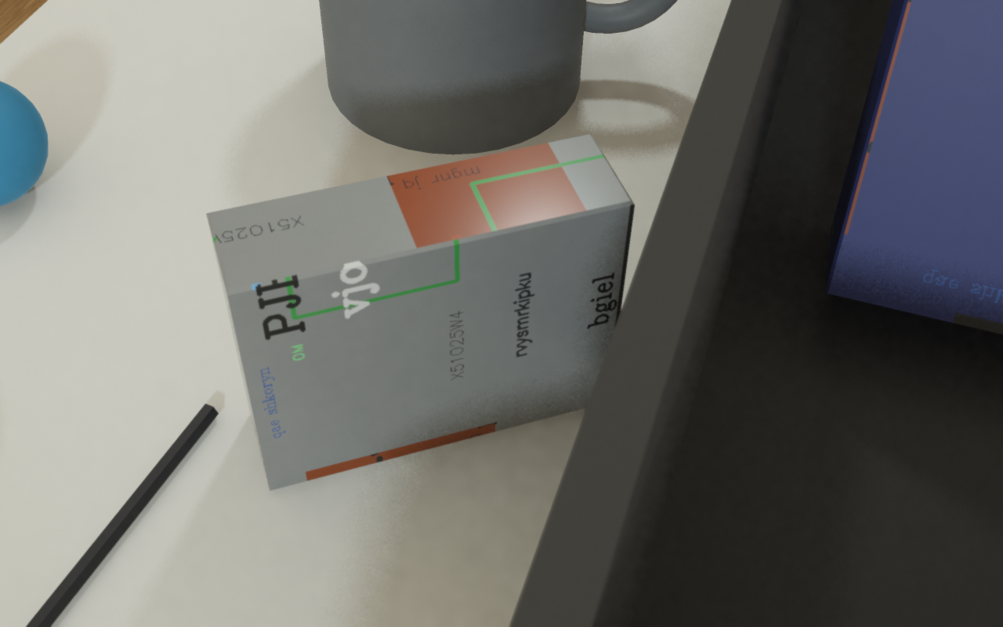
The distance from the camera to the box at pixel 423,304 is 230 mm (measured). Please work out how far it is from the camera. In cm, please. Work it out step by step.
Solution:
Depth ≈ 23.0 cm, as given
There's nothing to calculate: the depth is 23.0 cm.
